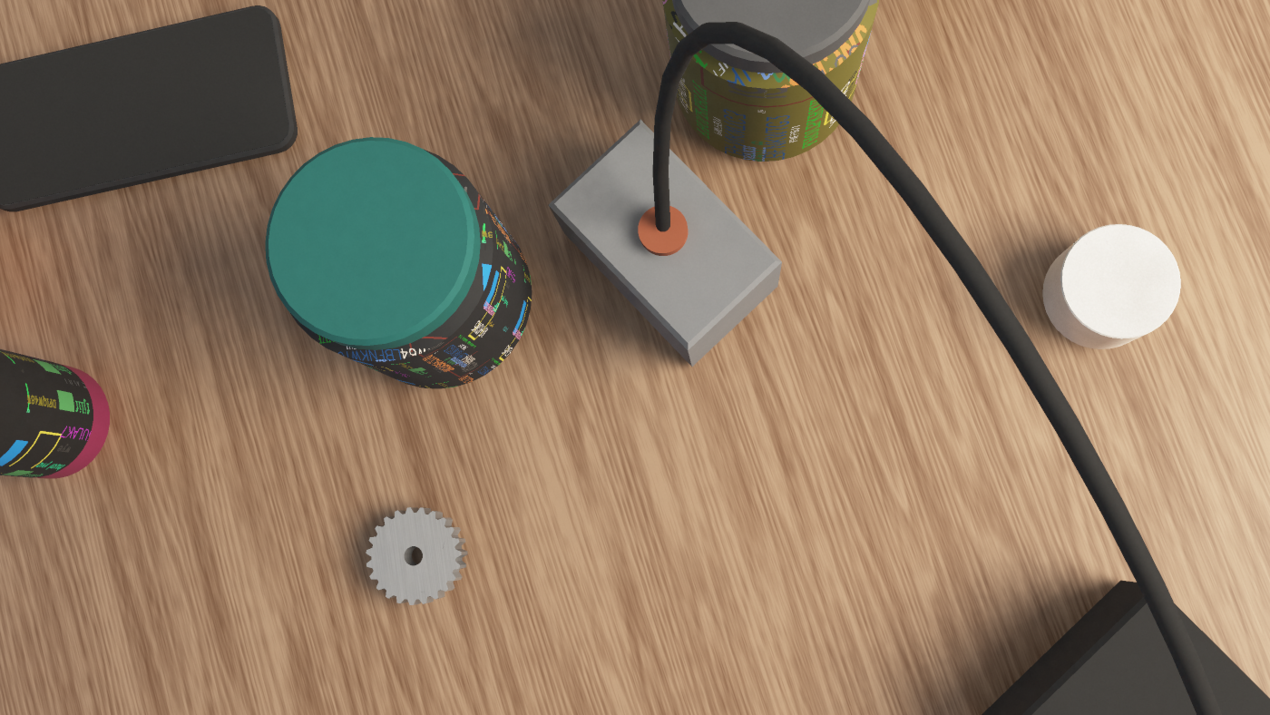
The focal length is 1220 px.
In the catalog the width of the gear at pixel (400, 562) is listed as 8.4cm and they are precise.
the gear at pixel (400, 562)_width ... 8.4cm
